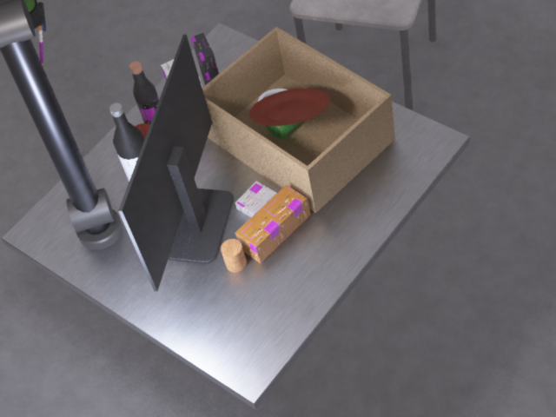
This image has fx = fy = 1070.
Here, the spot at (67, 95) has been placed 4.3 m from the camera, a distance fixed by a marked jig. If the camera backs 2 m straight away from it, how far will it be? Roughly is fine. Going by the figure you gave, it's 6.3 m.
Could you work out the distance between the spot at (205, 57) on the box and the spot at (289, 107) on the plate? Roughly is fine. 0.3 m
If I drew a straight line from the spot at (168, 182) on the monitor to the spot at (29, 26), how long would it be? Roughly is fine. It comes to 0.5 m.
